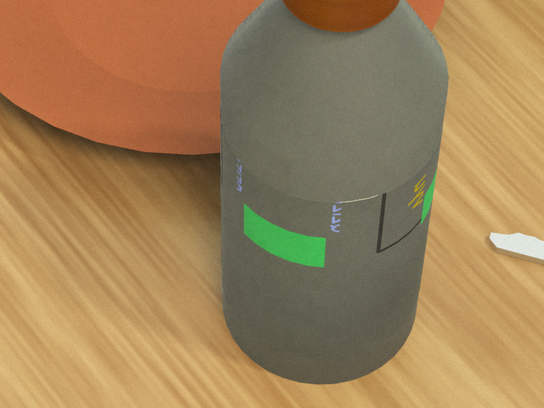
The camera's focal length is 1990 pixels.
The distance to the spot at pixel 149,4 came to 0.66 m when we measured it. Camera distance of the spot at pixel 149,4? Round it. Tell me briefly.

Along the camera's viewing axis, the spot at pixel 149,4 is 0.66 m out.

